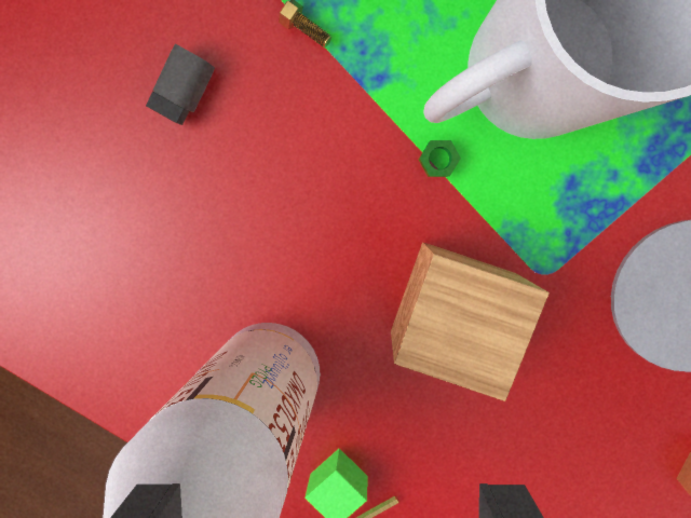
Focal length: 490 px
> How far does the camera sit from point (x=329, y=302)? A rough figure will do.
0.3m
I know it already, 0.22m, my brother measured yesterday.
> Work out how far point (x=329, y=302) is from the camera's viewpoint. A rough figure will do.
0.22m
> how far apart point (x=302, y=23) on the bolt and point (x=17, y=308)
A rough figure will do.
0.18m
